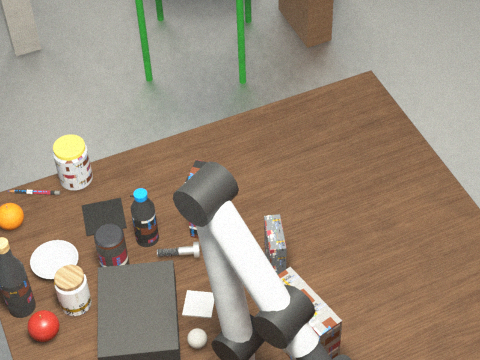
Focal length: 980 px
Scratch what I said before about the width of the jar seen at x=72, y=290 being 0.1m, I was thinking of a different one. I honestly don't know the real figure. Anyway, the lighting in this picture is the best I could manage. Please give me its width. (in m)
0.07m
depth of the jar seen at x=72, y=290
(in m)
2.09m
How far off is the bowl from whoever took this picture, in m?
2.27m
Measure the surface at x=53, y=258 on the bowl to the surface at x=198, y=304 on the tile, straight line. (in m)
0.37m
